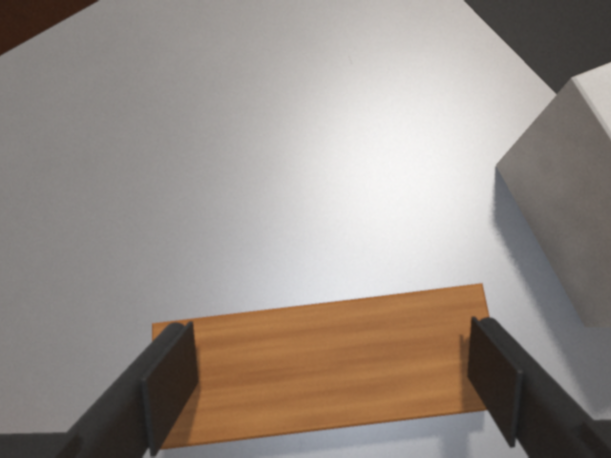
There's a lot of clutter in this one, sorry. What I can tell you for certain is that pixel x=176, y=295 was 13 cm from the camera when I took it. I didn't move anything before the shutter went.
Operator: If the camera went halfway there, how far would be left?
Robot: 6.5 cm
